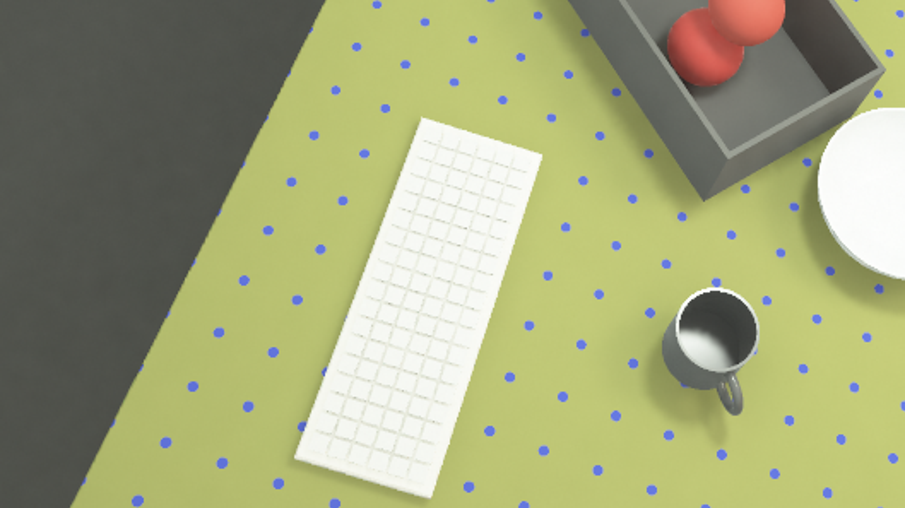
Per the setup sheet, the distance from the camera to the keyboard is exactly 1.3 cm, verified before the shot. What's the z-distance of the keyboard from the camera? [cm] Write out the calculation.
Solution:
1.3 cm can't be right, so I'll go by the picture.
True span ≈ 35.5 cm
Endpoints: (362, 478), (474, 134)
Span in the image = √((474 − 362)² + (478 − 134)²) = 362 px
Focal length ≈ 1340 px
Distance from the camera = focal length × true span ÷ span in the image = 1340 × 35.5 ÷ 362 = 131.4 cm
